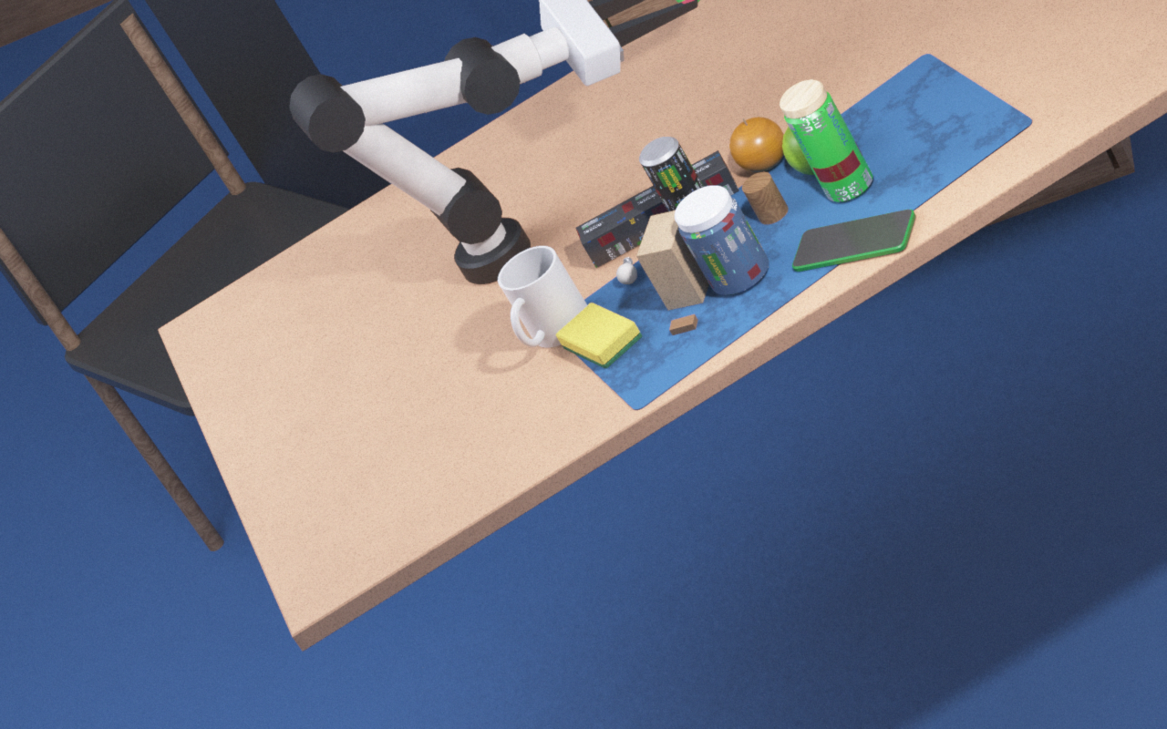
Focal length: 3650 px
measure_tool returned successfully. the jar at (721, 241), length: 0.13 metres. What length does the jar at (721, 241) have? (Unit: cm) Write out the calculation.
True span ≈ 13.0 cm, as given
So the length is 13.0 cm.
